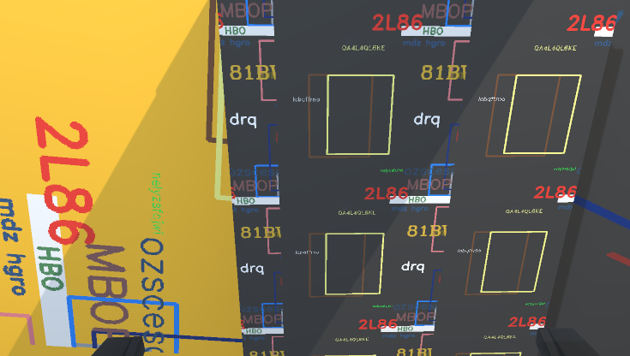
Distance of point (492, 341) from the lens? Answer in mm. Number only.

245

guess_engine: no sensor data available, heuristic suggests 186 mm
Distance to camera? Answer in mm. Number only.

245

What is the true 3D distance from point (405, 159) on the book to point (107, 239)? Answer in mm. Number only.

129

